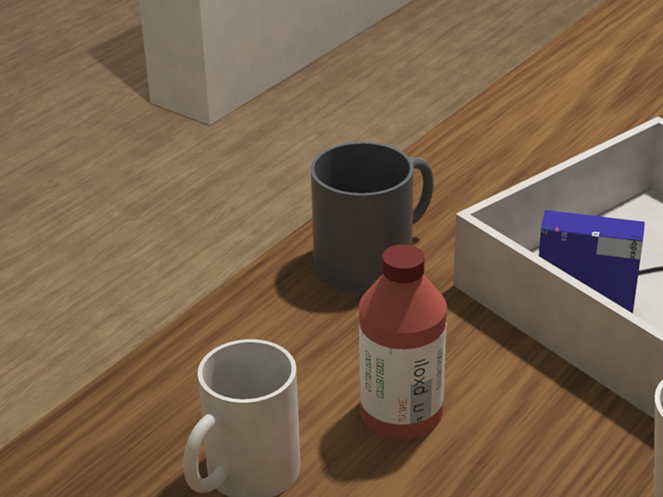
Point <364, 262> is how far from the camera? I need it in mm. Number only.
1154

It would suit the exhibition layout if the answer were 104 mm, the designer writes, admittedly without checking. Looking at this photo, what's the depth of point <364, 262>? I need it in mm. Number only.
1154

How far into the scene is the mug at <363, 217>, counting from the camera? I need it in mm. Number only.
1128

